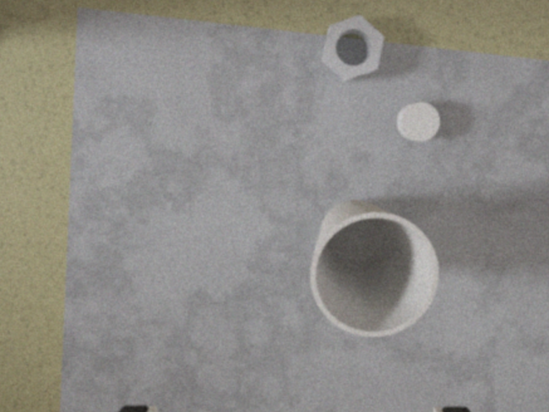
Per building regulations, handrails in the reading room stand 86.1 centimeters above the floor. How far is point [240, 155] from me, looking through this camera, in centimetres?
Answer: 40.6 centimeters
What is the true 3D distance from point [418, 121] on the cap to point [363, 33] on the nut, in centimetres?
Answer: 7.3 centimeters
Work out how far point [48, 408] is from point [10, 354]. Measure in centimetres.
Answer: 5.3 centimeters
